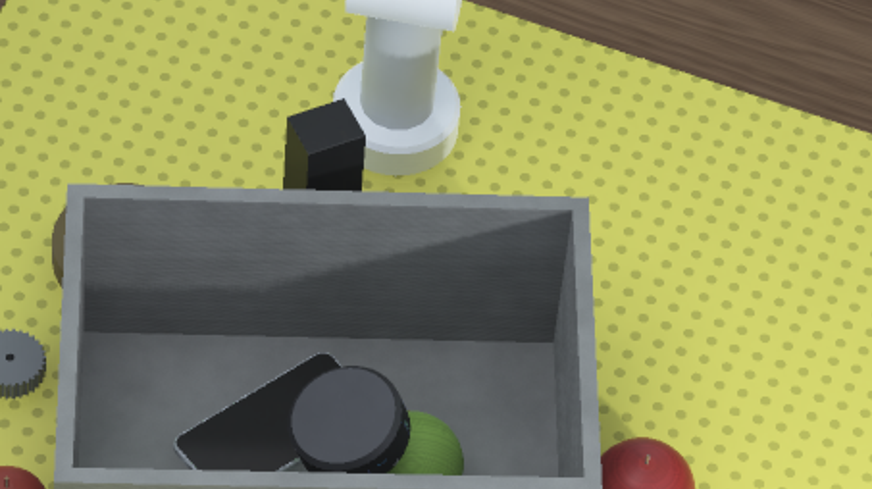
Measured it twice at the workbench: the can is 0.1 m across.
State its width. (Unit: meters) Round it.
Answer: 0.1 m
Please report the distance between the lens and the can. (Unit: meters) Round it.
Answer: 3.6 m
